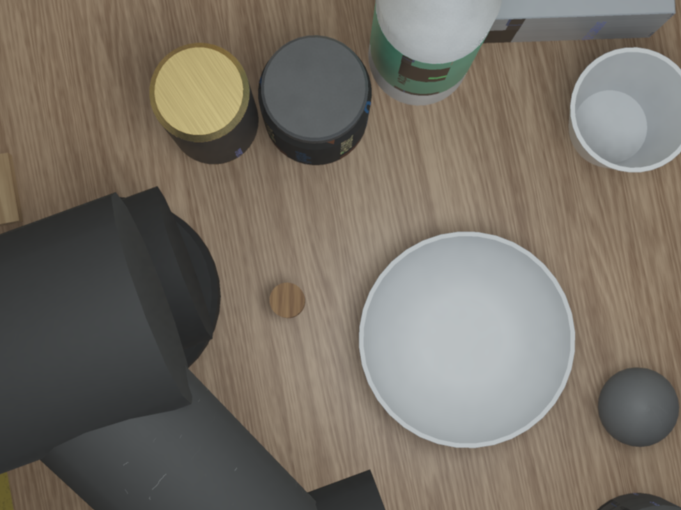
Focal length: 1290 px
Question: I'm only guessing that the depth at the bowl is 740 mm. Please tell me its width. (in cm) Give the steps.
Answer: Distance from the camera ≈ 91.6 cm
Opposite edges: (359, 339), (574, 339)
Size in pixels = 574 − 359 = 215 px
Physical size = distance from the camera × size in pixels ÷ focal length = 91.6 × 215 ÷ 1290 = 15.3 cm
